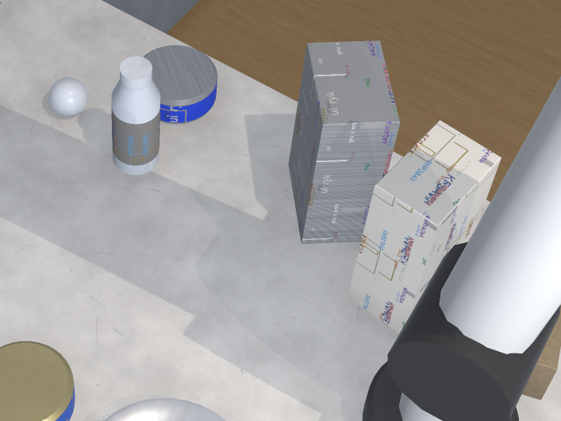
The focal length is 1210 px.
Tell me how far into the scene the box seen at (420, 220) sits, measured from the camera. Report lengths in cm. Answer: 96.5cm.
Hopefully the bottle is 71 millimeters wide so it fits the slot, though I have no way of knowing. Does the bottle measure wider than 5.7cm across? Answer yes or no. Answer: No.
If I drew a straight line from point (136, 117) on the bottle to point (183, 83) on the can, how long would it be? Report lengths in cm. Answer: 11.5cm.
